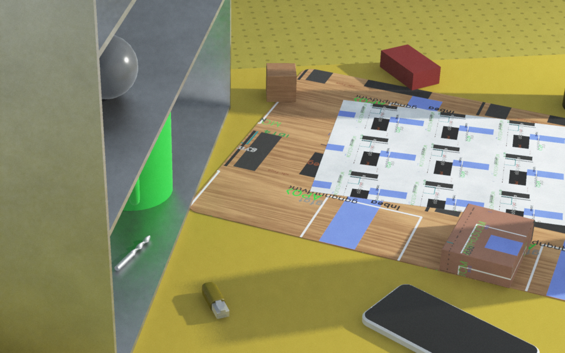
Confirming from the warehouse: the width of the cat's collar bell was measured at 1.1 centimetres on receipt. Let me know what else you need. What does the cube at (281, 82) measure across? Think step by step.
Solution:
Depth ≈ 141.5 cm
Endpoints: (266, 82), (296, 82)
Span in pixels = 296 - 266 = 30 px
Focal length ≈ 1210 px
Real span = depth · span in pixels / focal length = 141.5 · 30 / 1210 = 3.5 cm
